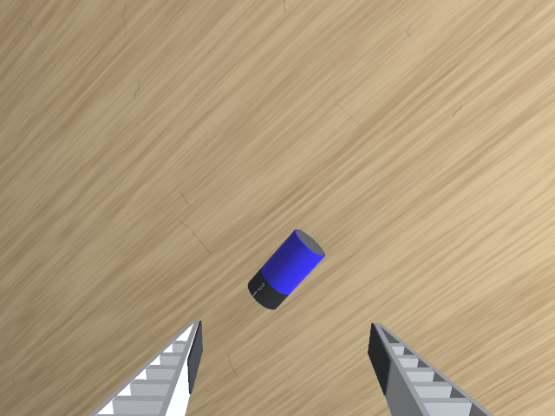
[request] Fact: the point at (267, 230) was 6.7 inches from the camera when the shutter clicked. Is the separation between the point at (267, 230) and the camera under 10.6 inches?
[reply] yes
